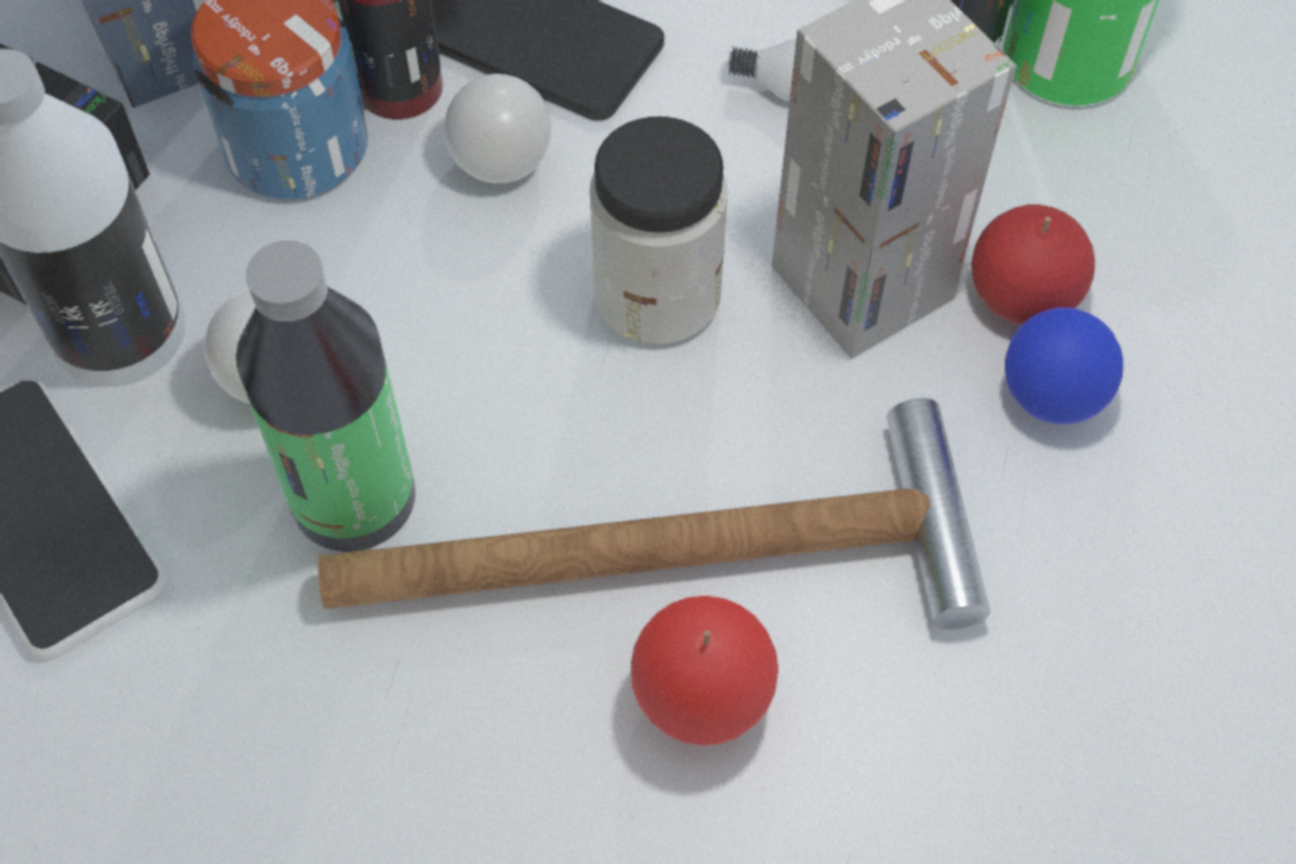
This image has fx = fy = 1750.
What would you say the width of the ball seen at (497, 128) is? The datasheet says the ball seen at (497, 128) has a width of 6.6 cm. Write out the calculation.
Real span ≈ 6.6 cm (as stated)
So the width is 6.6 cm.
